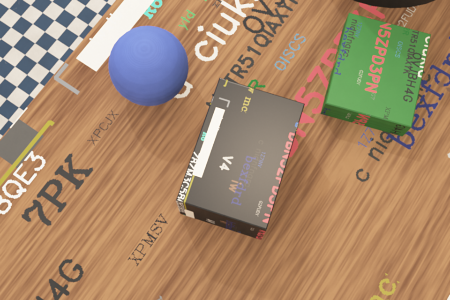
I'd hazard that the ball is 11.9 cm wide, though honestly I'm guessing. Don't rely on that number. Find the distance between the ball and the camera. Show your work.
Real size: about 6.5 cm
Edge pixels: (120, 37), (177, 94)
Apparent size = sqrt((177 - 120)^2 + (94 - 37)^2) = 81 px
Focal length: about 580 px
Depth = focal length * real size / apparent size = 580 * 6.5 / 81 = 46.5 cm
